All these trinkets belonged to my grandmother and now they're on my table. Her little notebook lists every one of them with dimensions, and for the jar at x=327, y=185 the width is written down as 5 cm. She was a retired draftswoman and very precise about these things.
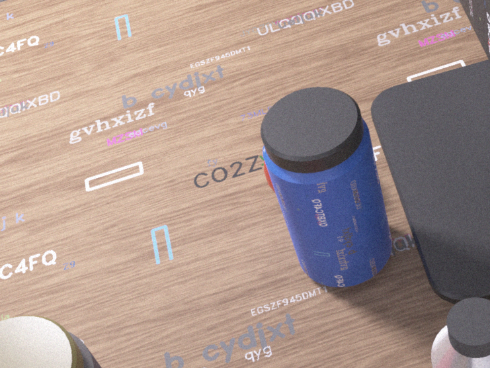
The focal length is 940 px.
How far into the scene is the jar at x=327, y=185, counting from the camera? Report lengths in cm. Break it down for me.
True span = 5.0 cm (as stated)
Endpoints: (277, 197), (378, 176)
Span in the image = √((378 − 277)² + (197 − 176)²) = 103 px
Distance = focal length × true span ÷ span in the image = 940 × 5.0 ÷ 103 = 45.6 cm
